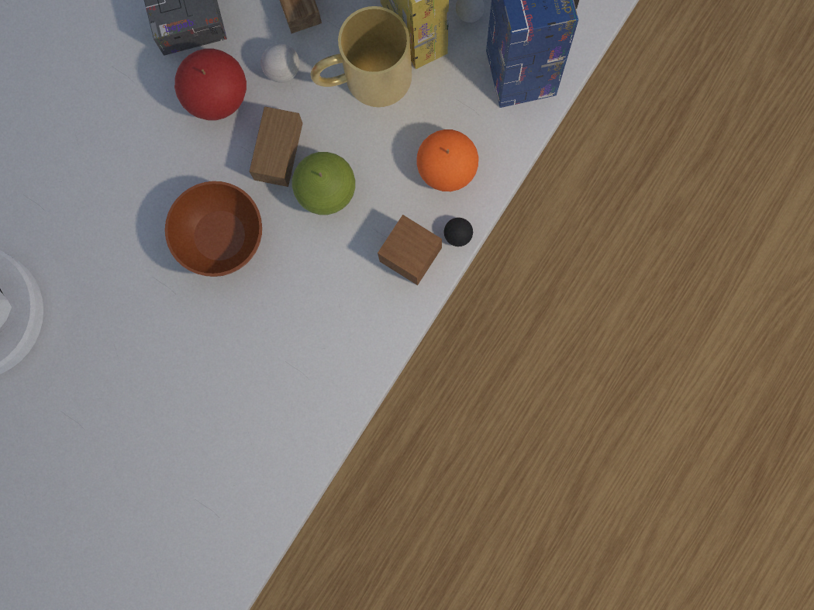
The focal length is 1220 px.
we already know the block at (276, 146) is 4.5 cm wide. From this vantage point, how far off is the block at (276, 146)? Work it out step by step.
Actual span = 4.5 cm (given)
Edges: (255, 141), (296, 151)
Apparent span = sqrt((296 - 255)**2 + (151 - 141)**2) = 42 px
Depth = focal length * actual span / apparent span = 1220 * 4.5 / 42 = 130.7 cm
